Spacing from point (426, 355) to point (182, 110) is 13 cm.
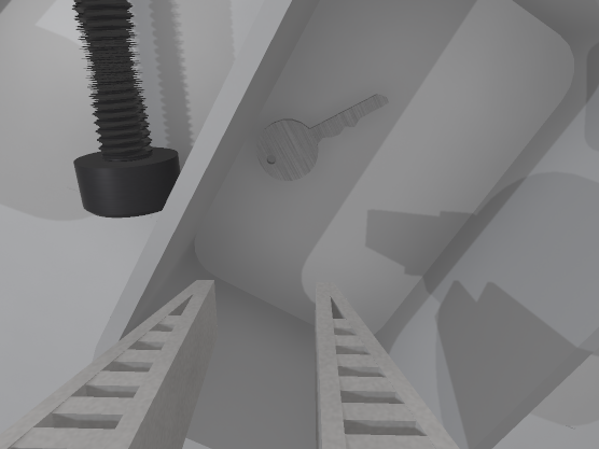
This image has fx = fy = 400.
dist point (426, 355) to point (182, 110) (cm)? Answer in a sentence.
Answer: The answer is 13 cm.
